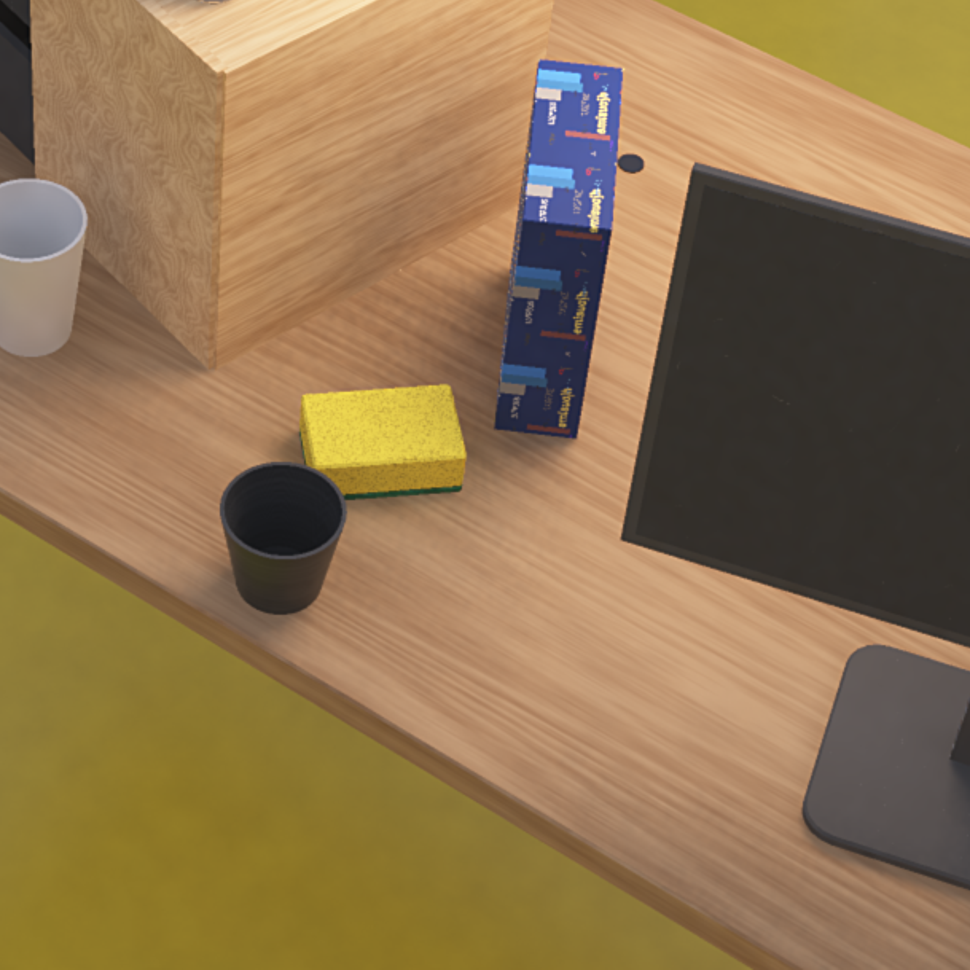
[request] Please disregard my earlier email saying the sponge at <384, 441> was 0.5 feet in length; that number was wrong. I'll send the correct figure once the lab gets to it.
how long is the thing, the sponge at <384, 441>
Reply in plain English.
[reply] around 0.4 feet
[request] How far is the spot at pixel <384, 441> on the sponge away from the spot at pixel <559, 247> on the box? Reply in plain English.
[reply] The distance is about 0.6 feet.
